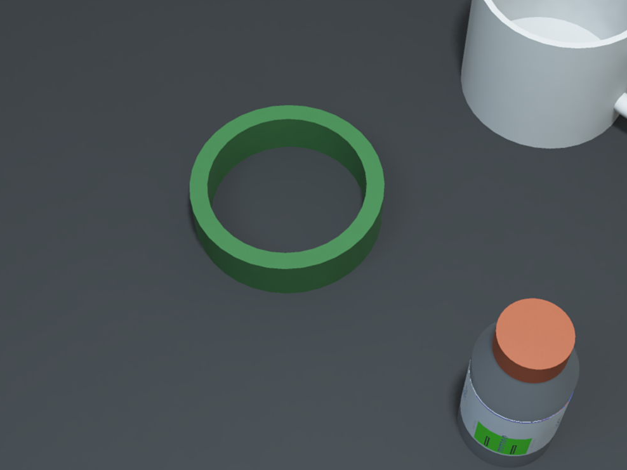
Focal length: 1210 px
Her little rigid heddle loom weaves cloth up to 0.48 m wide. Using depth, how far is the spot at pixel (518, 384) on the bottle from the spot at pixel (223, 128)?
Approximately 0.21 m
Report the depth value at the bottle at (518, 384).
Approximately 0.47 m
